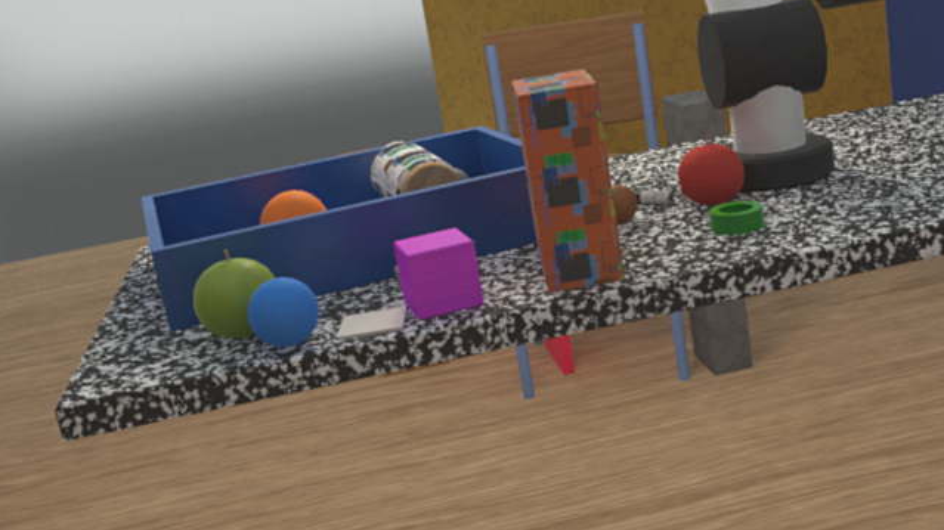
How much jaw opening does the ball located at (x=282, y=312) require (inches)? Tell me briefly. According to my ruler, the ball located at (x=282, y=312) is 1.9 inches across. From what you told me, 1.9 inches.
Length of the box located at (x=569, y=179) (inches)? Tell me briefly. It's 6.3 inches long.
